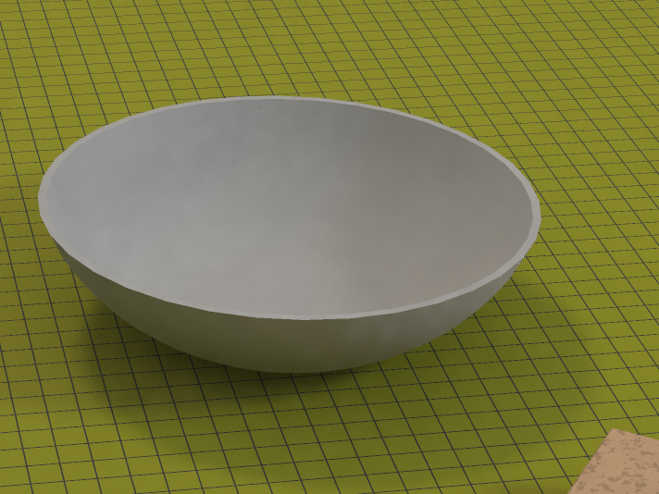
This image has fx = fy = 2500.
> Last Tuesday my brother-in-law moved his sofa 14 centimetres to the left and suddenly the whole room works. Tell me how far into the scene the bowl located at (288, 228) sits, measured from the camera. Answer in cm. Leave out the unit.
98
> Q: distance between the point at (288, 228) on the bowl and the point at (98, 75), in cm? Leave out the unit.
18
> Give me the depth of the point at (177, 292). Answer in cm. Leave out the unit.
93
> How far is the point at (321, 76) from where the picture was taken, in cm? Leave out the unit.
113
